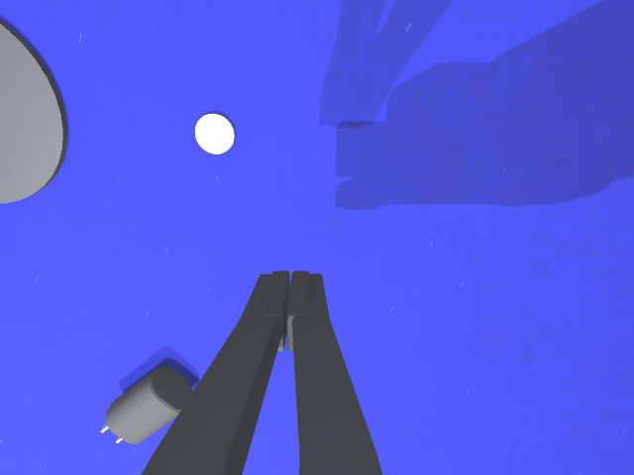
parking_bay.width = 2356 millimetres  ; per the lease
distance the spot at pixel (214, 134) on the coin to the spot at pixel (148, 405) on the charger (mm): 167
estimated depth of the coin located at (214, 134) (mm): 183
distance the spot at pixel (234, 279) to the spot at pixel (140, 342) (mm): 80
